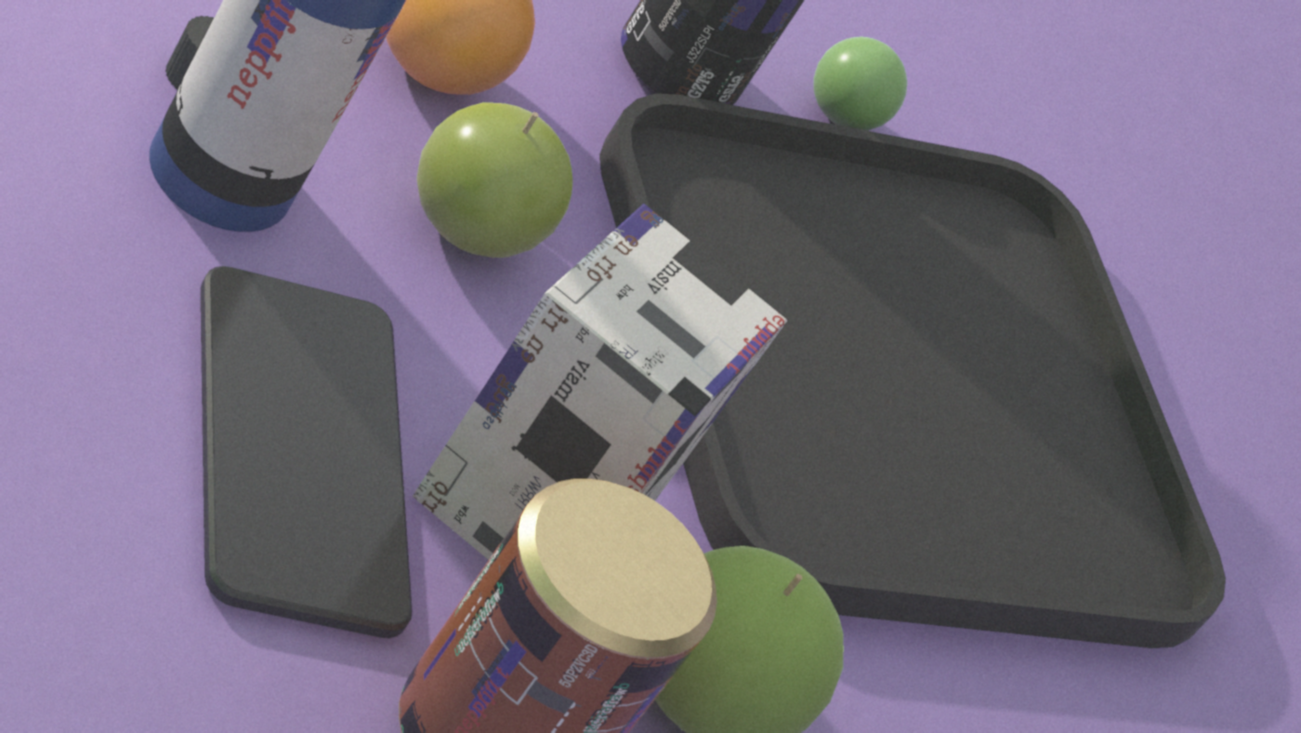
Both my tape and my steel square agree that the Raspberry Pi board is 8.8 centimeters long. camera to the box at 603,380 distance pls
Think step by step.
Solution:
Physical size ~ 14.0 cm
Endpoints: (484, 555), (705, 253)
Size in pixels = sqrt((705 - 484)**2 + (555 - 253)**2) = 374 px
Focal length ~ 3290 px
Depth = focal length * physical size / size in pixels = 3290 * 14.0 / 374 = 123.2 cm
